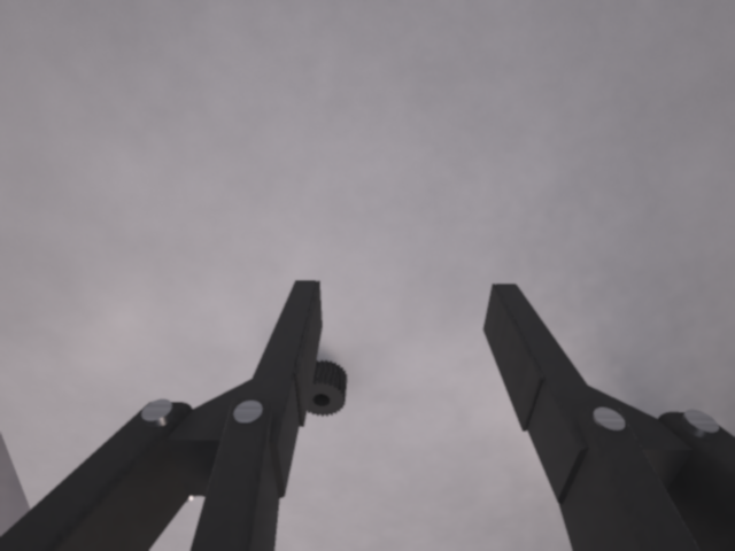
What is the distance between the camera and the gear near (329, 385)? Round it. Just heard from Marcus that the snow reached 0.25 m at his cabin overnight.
0.25 m
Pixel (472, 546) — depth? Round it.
0.39 m
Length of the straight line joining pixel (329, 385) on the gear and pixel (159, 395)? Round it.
0.14 m
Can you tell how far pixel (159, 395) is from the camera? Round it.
0.29 m
